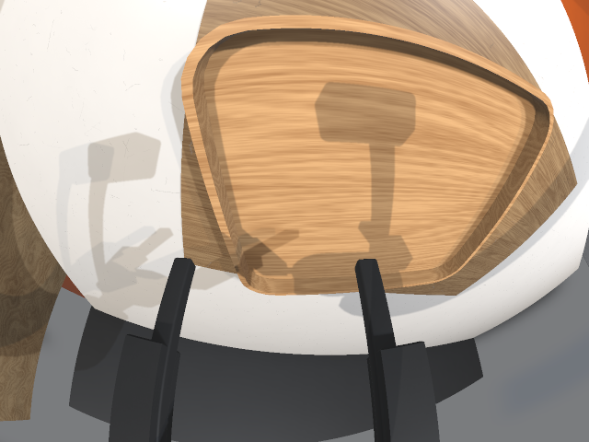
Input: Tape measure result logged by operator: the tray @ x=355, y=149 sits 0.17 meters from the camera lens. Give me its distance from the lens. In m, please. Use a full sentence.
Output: The tray @ x=355, y=149 has a depth from the camera of 0.17 meters.
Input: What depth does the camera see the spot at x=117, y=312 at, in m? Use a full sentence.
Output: Along the camera's viewing axis, the spot at x=117, y=312 is 0.525 meters out.
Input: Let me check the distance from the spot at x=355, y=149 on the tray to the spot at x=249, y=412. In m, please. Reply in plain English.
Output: Straight-line distance, the spot at x=355, y=149 on the tray to the spot at x=249, y=412: 0.833 meters.
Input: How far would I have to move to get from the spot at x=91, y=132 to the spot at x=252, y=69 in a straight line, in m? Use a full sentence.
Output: In the real scene, the spot at x=91, y=132 and the spot at x=252, y=69 are separated by 0.164 meters, point to point.
